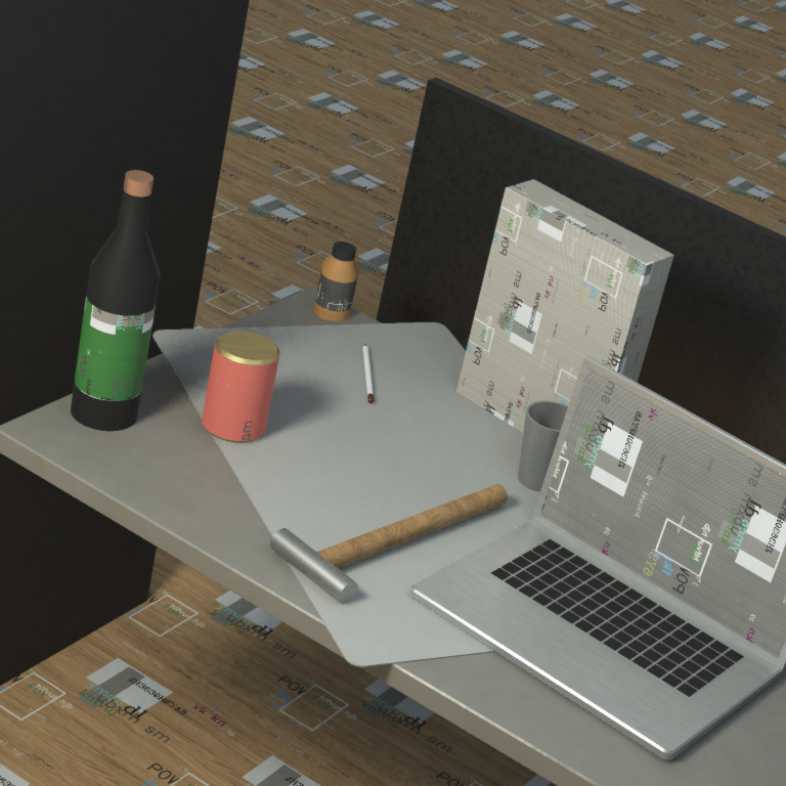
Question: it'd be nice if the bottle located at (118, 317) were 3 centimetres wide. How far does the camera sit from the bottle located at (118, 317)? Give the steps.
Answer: Real span ≈ 7.5 cm
Edges: (86, 295), (155, 305)
Span in pixels = sqrt((155 - 86)^2 + (305 - 295)^2) = 70 px
Focal length ≈ 2110 px
Depth = focal length * real span / span in pixels = 2110 * 7.5 / 70 = 226.1 cm
